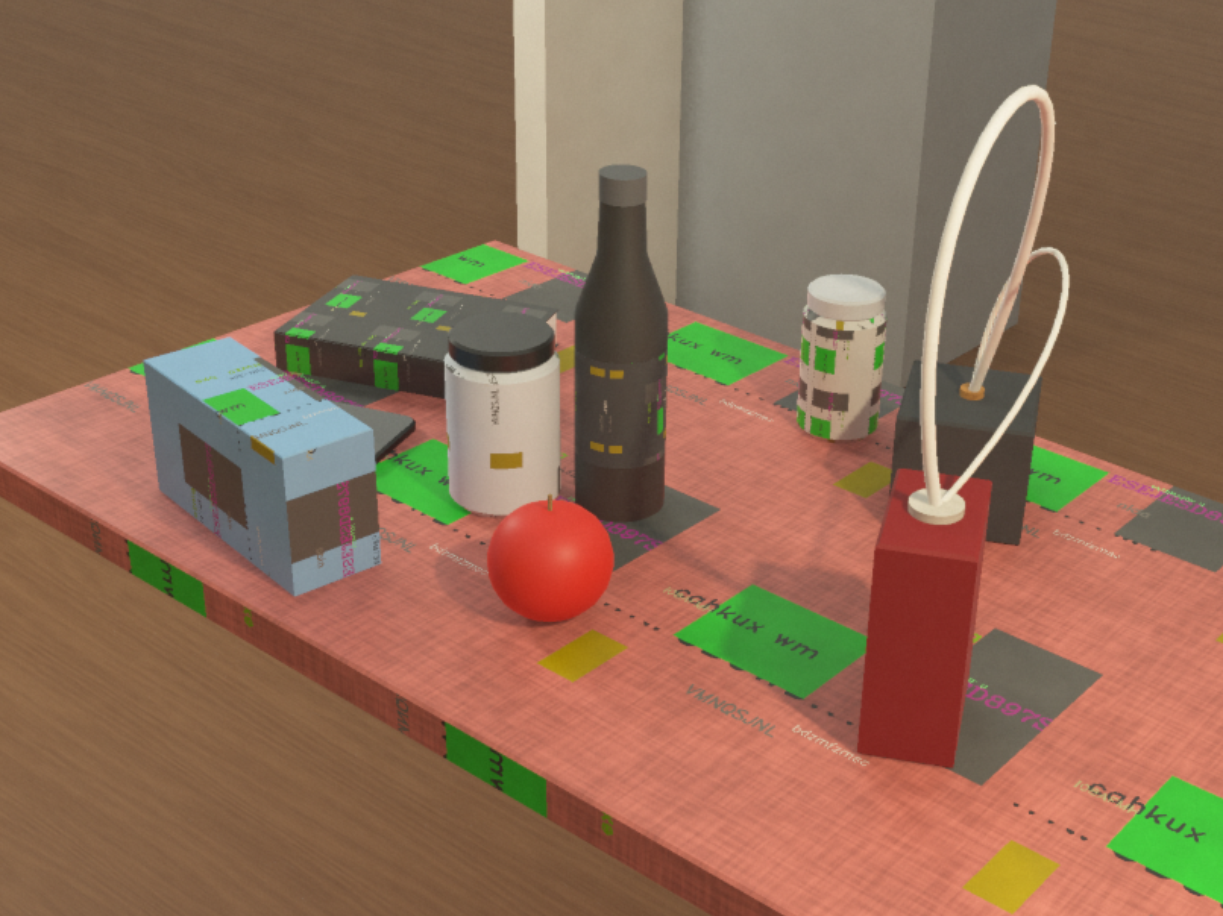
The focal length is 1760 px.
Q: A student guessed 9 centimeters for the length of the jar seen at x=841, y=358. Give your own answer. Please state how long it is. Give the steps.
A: Distance from the camera ≈ 125.7 cm
Opposite edges: (835, 442), (847, 274)
Apparent span = √((847 - 835)² + (442 - 274)²) = 168 px
True span = distance from the camera · apparent span / focal length = 125.7 · 168 / 1760 = 12.0 cm
